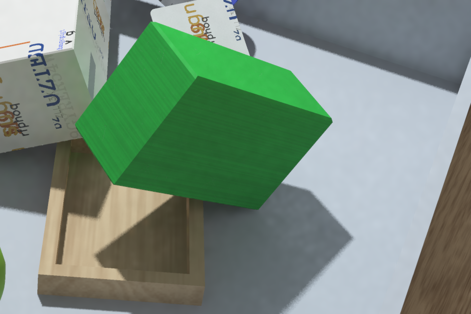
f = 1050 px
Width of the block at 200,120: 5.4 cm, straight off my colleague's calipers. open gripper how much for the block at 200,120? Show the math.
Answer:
True size = 5.4 cm (your figure)
There's nothing to calculate: the width is 5.4 cm.
